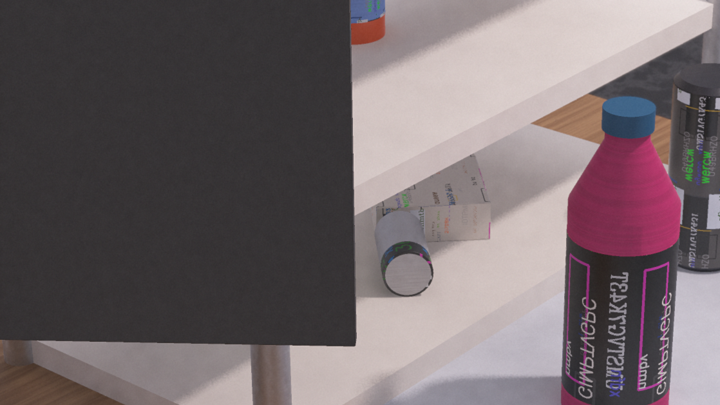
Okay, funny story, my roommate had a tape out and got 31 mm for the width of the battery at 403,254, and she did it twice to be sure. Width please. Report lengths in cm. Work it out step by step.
Real size = 3.1 cm (as stated)
So the width is 3.1 cm.
